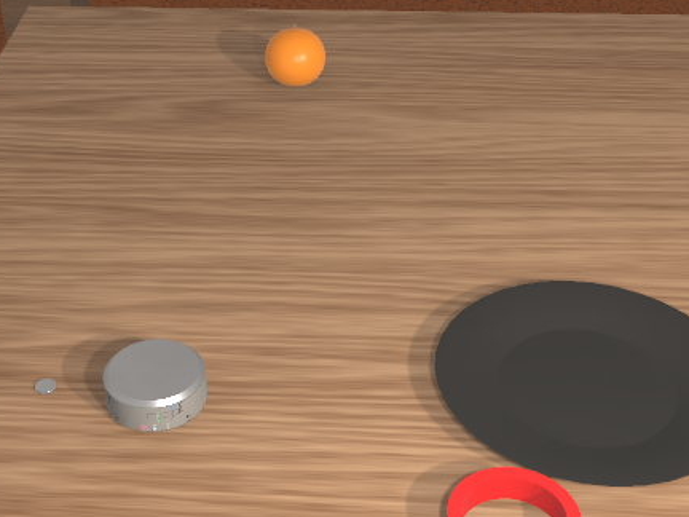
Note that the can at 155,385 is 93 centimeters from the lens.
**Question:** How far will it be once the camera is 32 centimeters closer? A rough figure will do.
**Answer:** 61 centimeters

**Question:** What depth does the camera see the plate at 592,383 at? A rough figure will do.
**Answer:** approx. 99 centimeters

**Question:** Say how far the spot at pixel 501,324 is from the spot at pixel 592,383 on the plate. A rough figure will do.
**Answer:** approx. 10 centimeters

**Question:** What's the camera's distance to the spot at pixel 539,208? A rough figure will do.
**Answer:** approx. 122 centimeters

